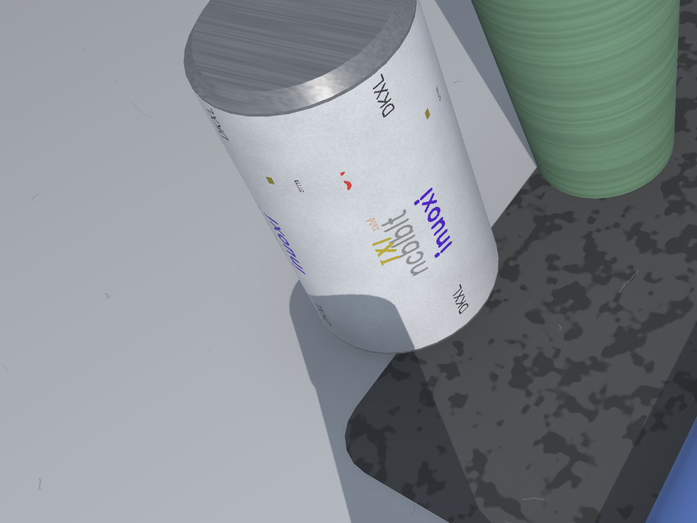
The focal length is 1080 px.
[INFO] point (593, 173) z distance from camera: 36 cm.
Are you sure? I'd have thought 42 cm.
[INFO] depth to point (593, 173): 36 cm.
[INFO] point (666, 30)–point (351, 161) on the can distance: 11 cm.
